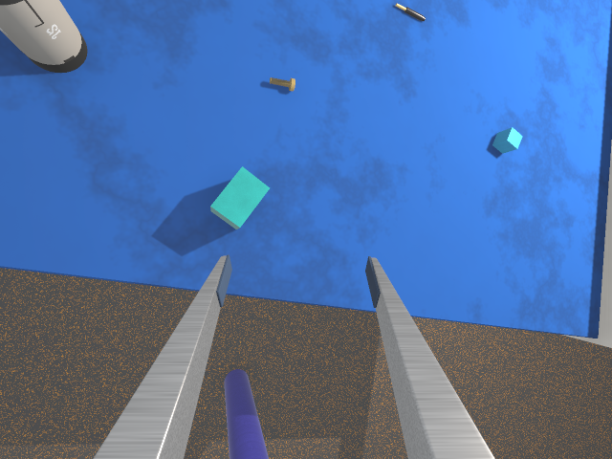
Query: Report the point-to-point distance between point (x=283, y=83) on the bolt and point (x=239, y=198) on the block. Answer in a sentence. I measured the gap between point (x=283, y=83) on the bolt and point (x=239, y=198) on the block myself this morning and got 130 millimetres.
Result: You said it's 130 millimetres.
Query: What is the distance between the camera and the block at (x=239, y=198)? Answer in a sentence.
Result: The depth is 229 millimetres.
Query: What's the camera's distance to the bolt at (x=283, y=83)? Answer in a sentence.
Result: It's 278 millimetres away.
